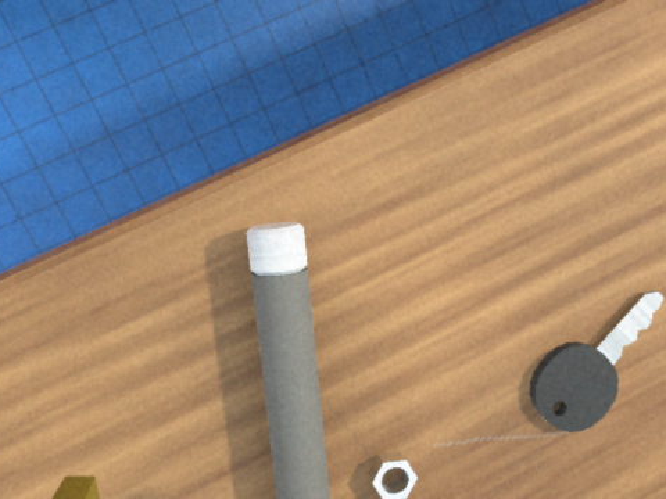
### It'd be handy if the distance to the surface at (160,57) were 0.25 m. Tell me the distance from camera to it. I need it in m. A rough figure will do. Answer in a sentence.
The surface at (160,57) sits 0.98 m from the camera.

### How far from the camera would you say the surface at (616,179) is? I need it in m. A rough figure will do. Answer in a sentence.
Relative to the camera, the surface at (616,179) sits at a depth of 0.18 m.

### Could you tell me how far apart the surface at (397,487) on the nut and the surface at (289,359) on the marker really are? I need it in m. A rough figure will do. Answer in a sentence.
The distance from the surface at (397,487) on the nut to the surface at (289,359) on the marker is 0.05 m.

